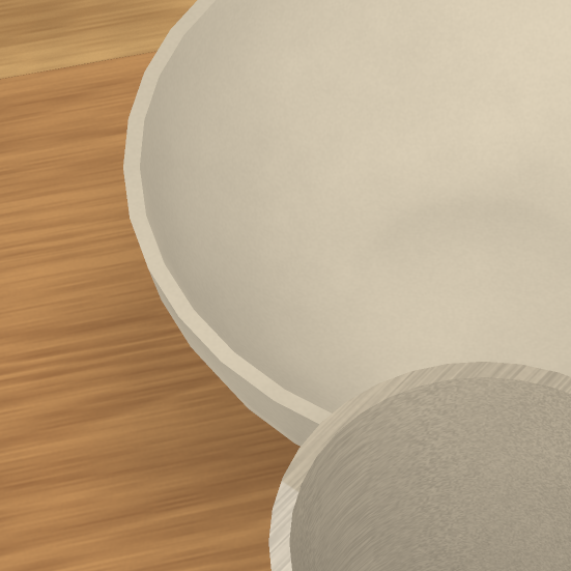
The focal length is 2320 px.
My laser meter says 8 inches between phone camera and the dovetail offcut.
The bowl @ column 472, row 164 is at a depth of 18.9 inches.
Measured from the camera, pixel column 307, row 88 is 18.6 inches away.
